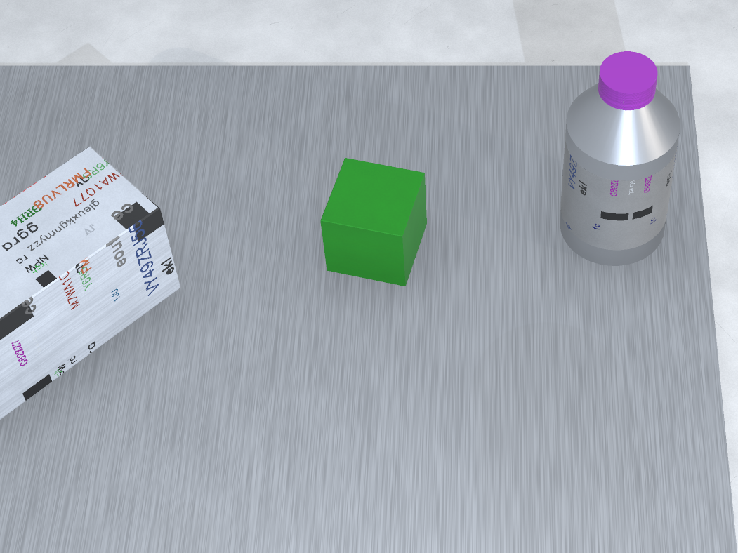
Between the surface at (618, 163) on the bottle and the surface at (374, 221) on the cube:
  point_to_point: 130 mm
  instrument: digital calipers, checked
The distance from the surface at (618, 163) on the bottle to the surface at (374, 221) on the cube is 130 mm.
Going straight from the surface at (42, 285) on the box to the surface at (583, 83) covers 346 mm.
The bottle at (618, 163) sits 787 mm from the camera.
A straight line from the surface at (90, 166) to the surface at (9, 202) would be 45 mm long.
